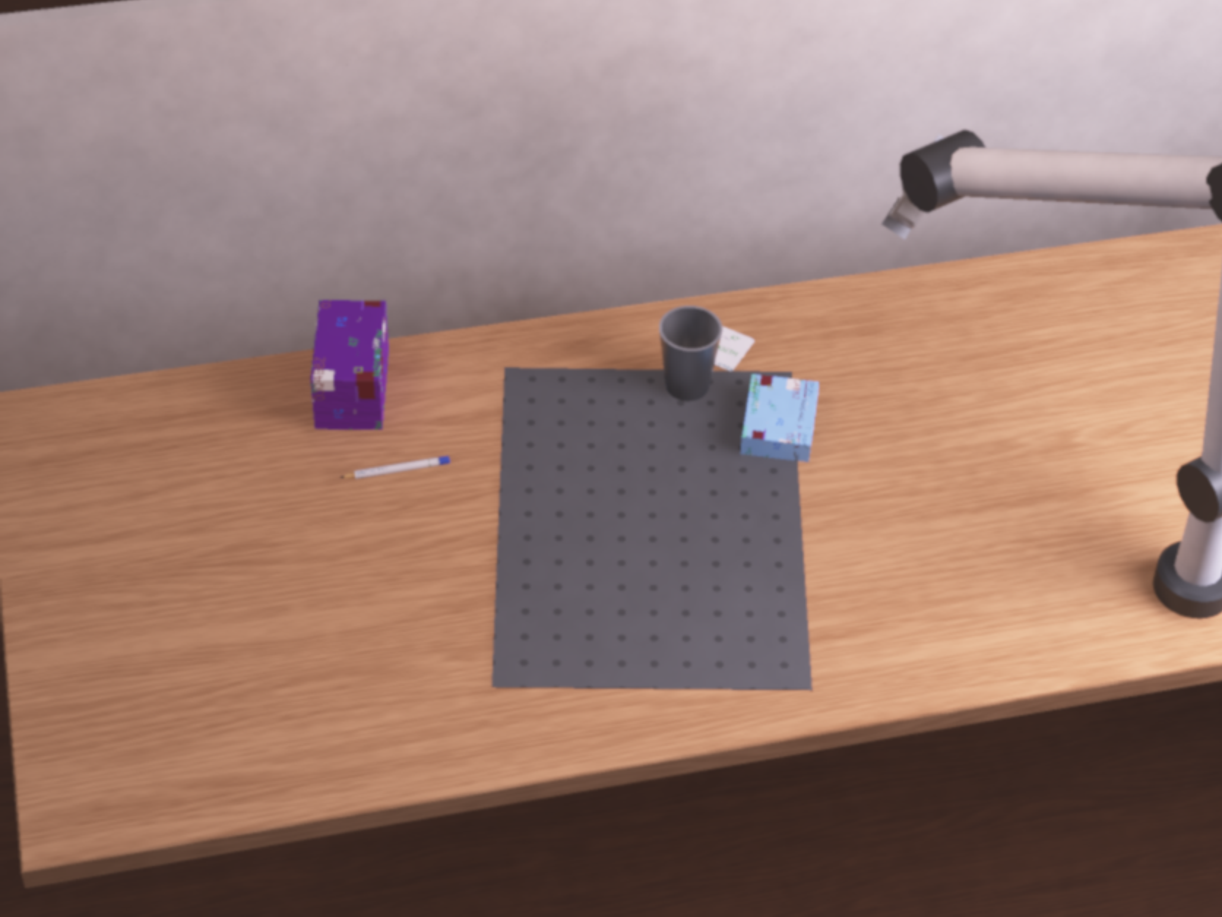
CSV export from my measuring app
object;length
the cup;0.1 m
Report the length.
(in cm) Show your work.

Physical size = 10.0 cm (as stated)
There's nothing to calculate: the length is 10.0 cm.
